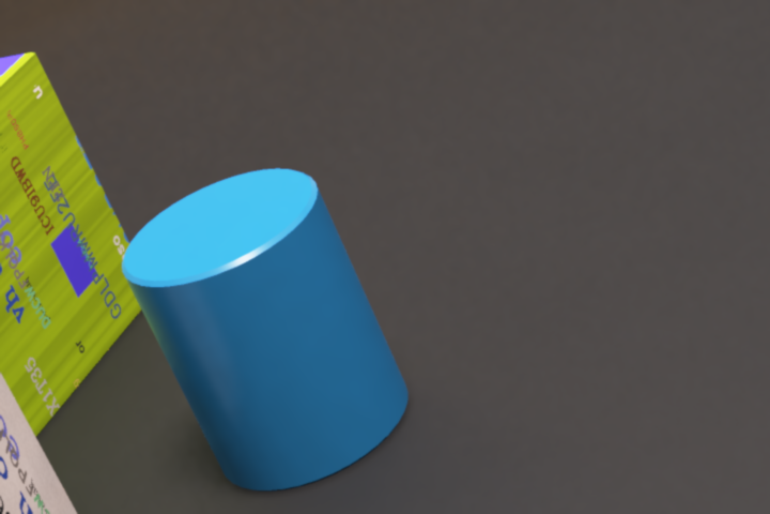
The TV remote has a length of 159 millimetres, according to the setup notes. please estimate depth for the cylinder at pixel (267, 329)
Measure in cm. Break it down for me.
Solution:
Real size ≈ 8.9 cm
Endpoints: (200, 189), (340, 470)
Size in the image = sqrt((340 - 200)^2 + (470 - 189)^2) = 314 px
Focal length ≈ 2240 px
Depth = focal length * real size / size in the image = 2240 * 8.9 / 314 = 63.5 cm
